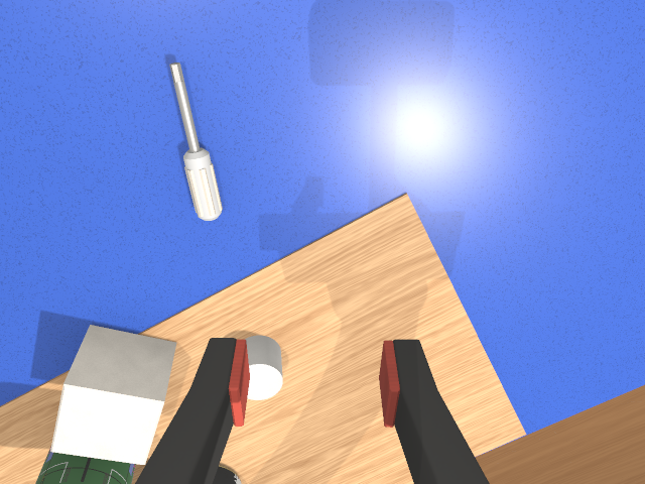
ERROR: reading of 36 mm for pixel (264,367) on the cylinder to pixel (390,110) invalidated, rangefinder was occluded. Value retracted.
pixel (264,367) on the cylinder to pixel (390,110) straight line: 201 mm
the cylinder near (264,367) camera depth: 381 mm
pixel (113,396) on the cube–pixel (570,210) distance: 345 mm
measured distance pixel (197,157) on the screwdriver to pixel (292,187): 67 mm
